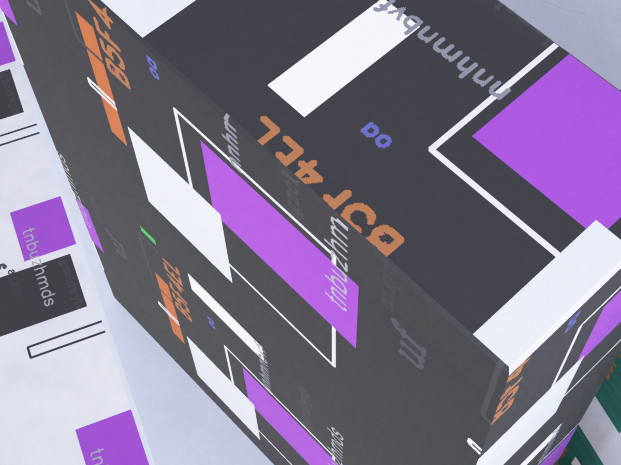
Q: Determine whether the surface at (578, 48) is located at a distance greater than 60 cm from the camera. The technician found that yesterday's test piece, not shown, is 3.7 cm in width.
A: No
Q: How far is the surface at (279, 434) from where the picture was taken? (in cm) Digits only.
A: 34.5
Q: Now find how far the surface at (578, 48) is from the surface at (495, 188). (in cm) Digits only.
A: 29.7
